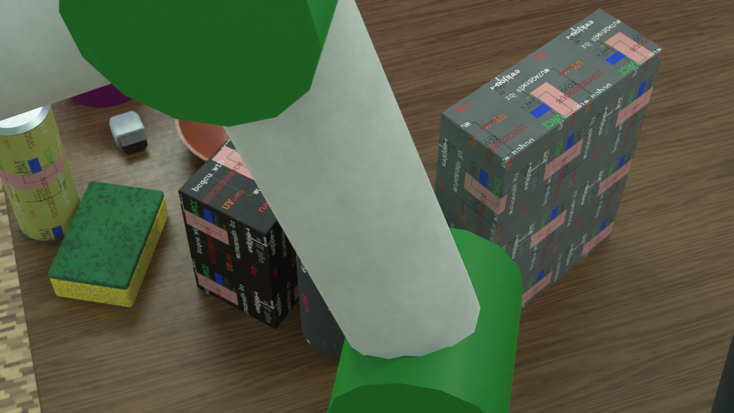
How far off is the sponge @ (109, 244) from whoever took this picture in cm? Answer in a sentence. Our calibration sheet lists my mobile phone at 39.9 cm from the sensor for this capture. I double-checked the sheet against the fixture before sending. The depth is 84.9 cm.
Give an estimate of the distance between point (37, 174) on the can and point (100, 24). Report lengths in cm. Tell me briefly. ~47.5 cm
